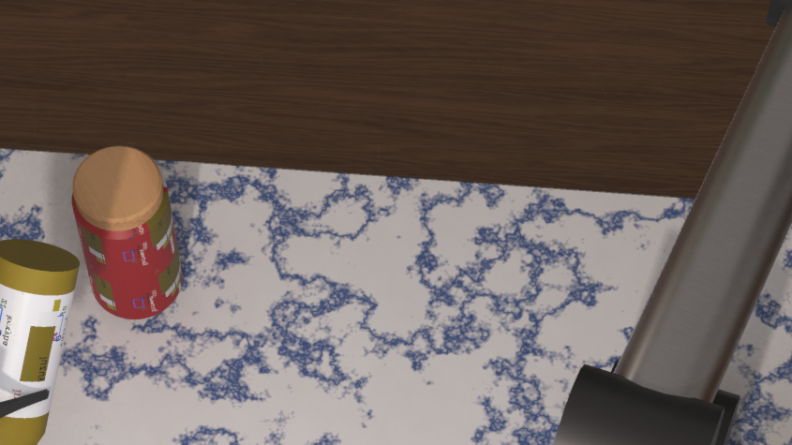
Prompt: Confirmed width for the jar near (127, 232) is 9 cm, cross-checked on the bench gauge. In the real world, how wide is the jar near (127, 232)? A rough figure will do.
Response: 9 cm wide.

